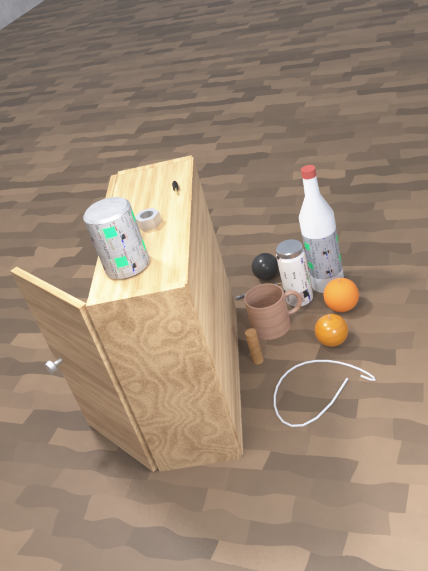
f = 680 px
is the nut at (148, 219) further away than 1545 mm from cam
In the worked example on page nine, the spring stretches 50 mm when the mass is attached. no
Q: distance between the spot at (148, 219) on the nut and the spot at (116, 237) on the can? 149 mm
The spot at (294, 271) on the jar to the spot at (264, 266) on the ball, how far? 141 mm
